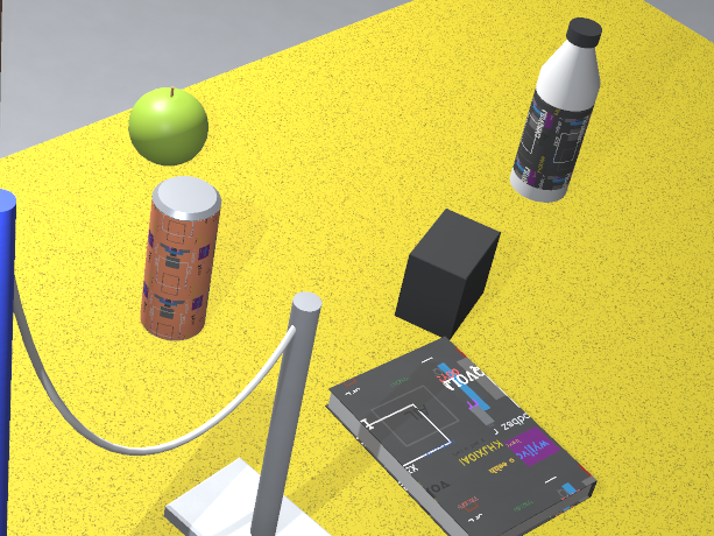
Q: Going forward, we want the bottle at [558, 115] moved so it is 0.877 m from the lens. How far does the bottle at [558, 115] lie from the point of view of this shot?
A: roughly 1.422 m
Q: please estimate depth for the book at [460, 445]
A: roughly 1.2 m
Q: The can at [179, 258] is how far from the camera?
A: roughly 1.2 m
